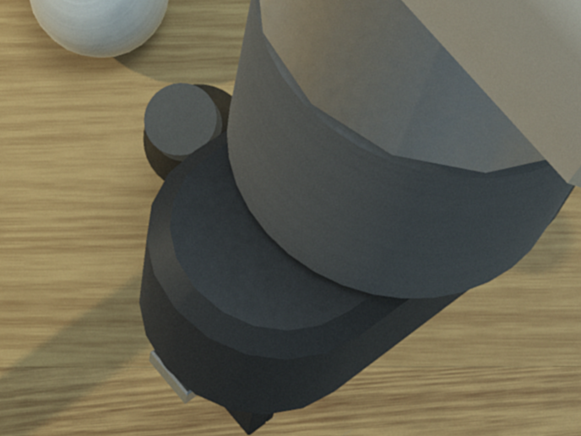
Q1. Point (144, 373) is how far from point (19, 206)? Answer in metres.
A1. 0.104 m.

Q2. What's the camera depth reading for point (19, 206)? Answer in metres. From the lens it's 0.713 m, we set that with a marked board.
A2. 0.713 m.

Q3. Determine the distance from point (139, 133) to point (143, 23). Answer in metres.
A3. 0.062 m.

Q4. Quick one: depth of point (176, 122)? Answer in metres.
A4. 0.587 m.

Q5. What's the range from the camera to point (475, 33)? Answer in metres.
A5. 0.181 m.

